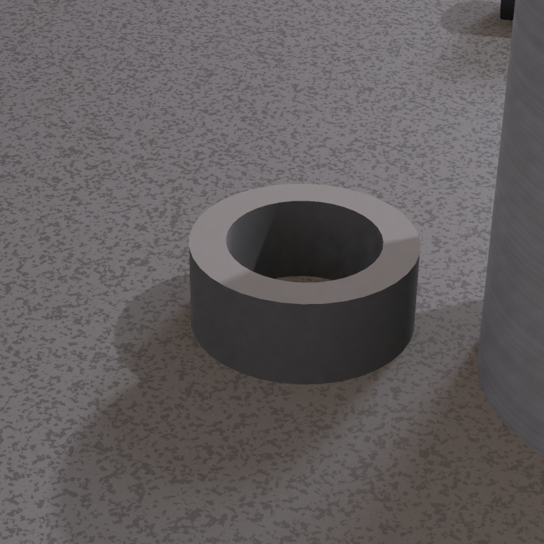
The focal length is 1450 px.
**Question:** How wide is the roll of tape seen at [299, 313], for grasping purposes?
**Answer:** About 4.5 centimetres

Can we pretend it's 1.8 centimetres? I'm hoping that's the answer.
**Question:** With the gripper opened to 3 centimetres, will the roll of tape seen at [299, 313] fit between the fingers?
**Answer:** No

